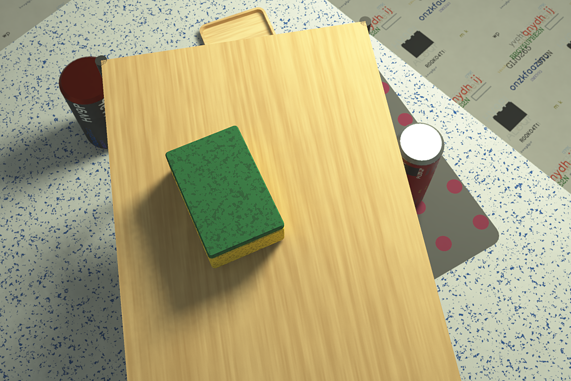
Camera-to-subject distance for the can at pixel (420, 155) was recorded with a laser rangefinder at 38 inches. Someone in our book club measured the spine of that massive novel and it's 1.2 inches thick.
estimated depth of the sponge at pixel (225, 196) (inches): 28
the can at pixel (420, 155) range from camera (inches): 38
